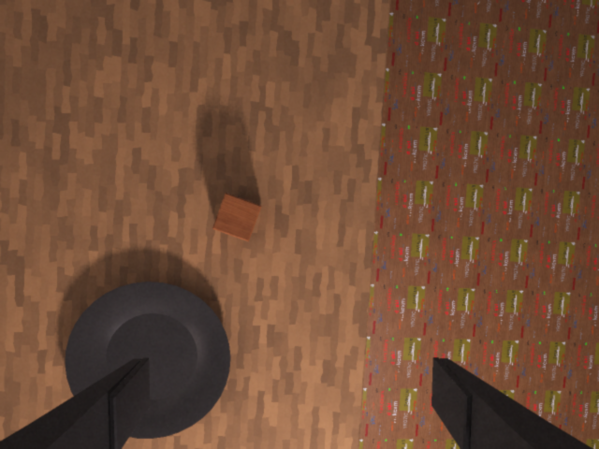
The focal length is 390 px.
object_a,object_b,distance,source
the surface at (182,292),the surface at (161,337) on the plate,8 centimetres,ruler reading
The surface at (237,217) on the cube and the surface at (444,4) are 166 centimetres apart.
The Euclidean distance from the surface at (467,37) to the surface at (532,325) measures 134 centimetres.
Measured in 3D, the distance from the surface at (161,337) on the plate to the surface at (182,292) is 8 centimetres.
